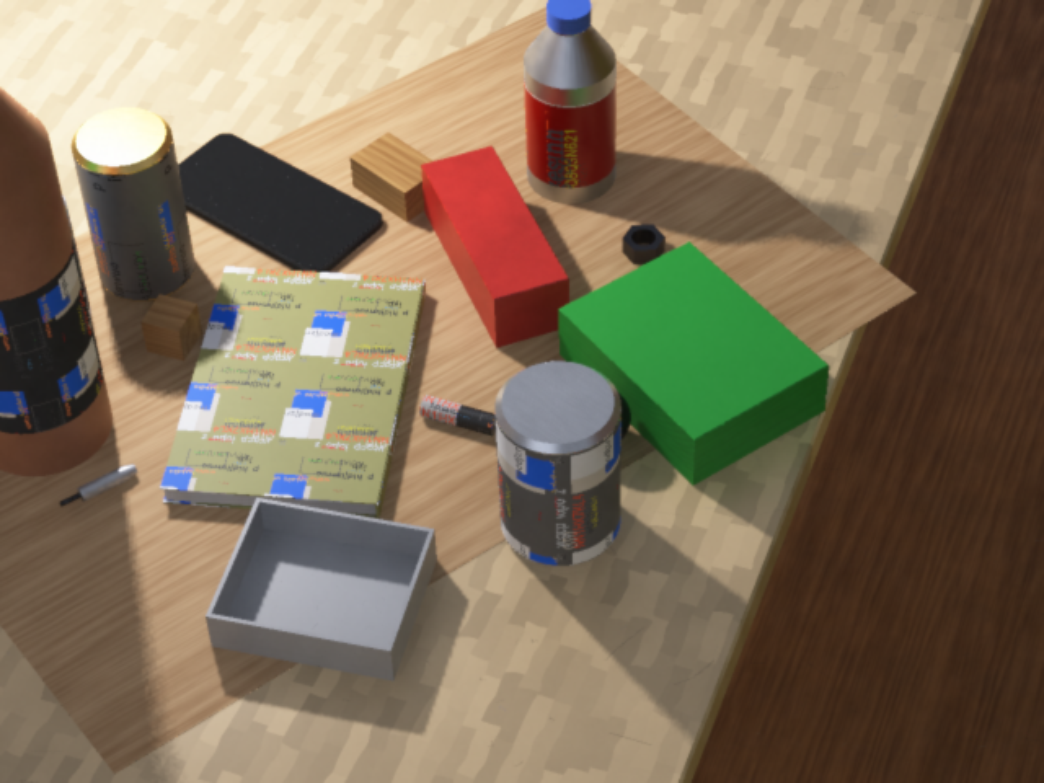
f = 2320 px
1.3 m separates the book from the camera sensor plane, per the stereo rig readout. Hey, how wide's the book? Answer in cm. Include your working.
Depth ≈ 130.0 cm (your figure)
Opposite edges: (194, 370), (400, 413)
Span in pixels = sqrt((400 - 194)^2 + (413 - 370)^2) = 210 px
True span = depth * span in pixels / focal length = 130.0 * 210 / 2320 = 11.8 cm
